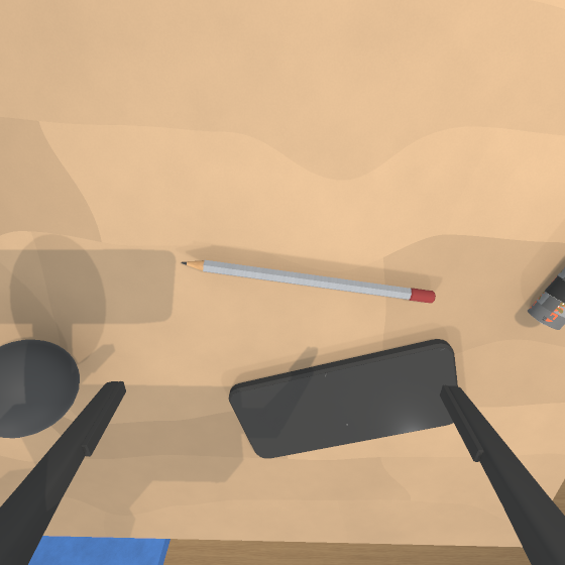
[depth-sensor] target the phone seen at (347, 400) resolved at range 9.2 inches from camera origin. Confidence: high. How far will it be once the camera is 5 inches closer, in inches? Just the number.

4.2

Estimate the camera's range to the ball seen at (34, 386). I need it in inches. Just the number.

7.4

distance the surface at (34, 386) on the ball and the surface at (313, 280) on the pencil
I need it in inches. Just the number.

6.5

